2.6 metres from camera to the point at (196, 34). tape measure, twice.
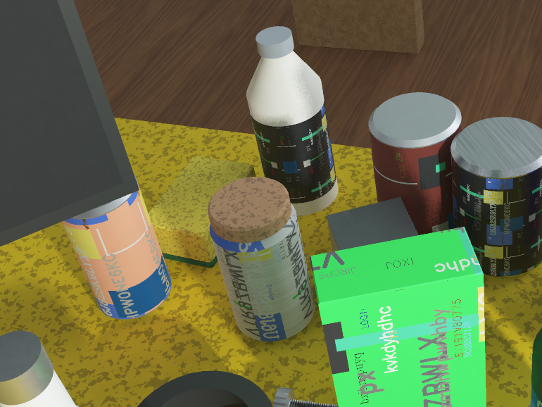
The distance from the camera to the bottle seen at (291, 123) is 0.724 metres.
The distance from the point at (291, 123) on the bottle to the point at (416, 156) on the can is 0.114 metres.
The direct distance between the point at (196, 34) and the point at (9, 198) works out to 2.094 metres.
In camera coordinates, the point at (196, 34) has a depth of 2.6 metres.
